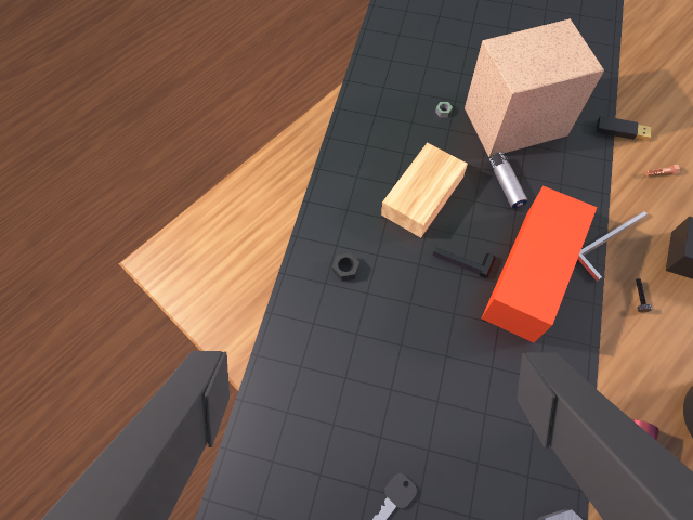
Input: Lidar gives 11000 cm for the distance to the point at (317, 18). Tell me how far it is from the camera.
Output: It looks closer to 158.2 cm, so I'd double-check that 11000 cm.
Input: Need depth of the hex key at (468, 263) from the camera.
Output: 43.6 cm.
